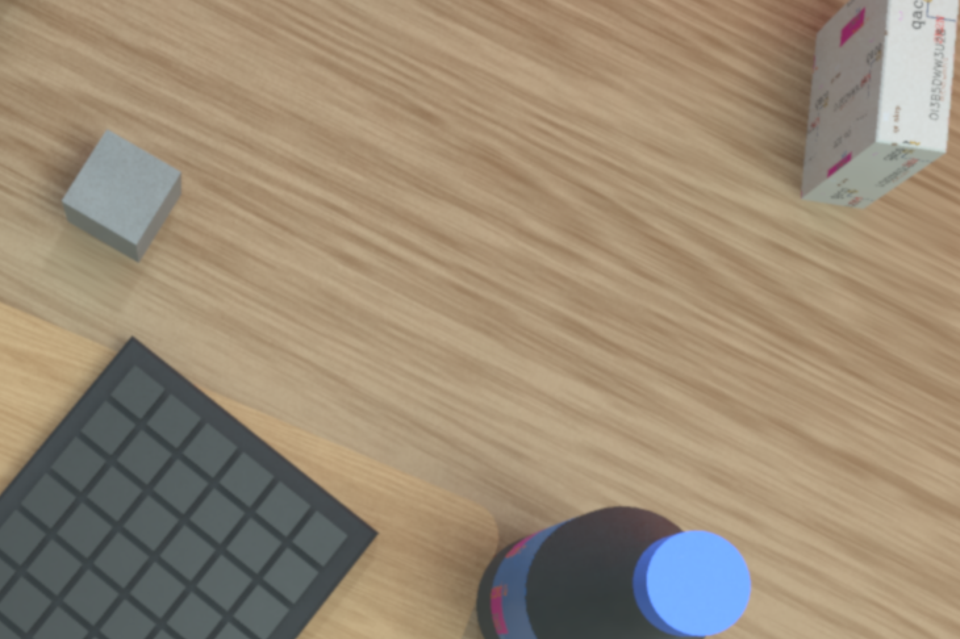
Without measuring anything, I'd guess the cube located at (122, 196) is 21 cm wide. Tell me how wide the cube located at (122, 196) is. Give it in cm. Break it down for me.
Depth: about 76.0 cm
Opposite edges: (80, 171), (164, 220)
Apparent size = sqrt((164 - 80)^2 + (220 - 171)^2) = 97 px
Focal length: about 1860 px
Actual size = depth * apparent size / focal length = 76.0 * 97 / 1860 = 4.0 cm
